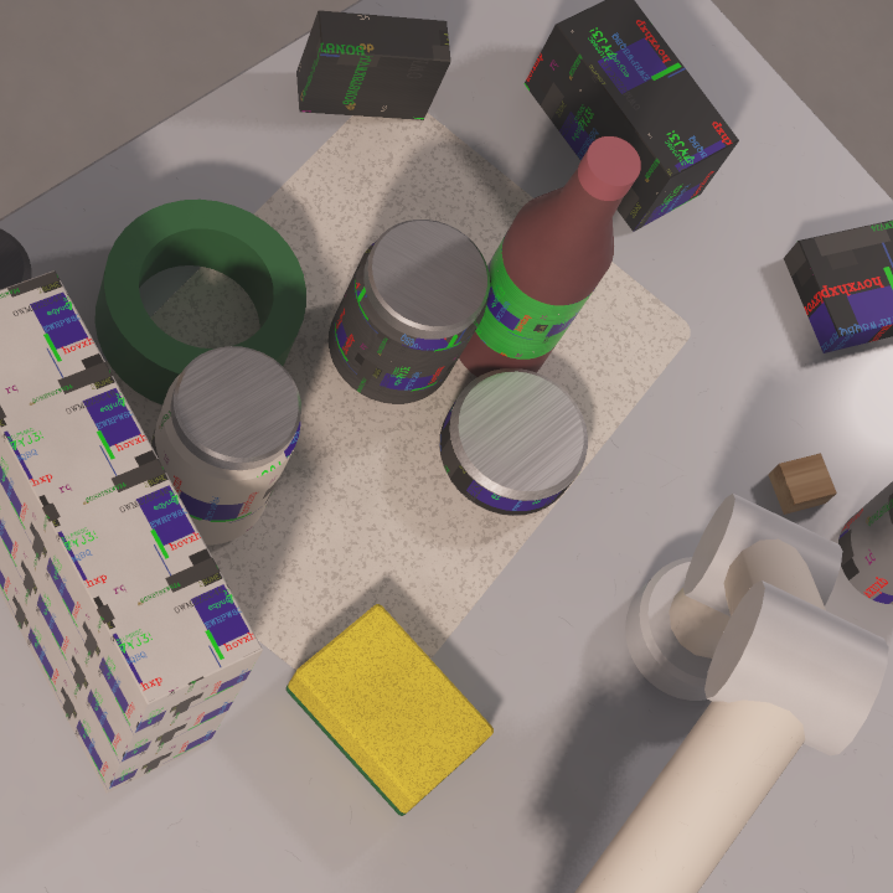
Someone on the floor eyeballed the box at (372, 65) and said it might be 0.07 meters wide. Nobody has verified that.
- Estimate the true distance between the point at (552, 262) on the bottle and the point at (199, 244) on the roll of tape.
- 0.22 meters.
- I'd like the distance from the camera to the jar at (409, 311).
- 1.25 meters.
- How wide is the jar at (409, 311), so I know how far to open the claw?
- 0.07 meters.
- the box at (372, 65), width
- 0.09 meters.
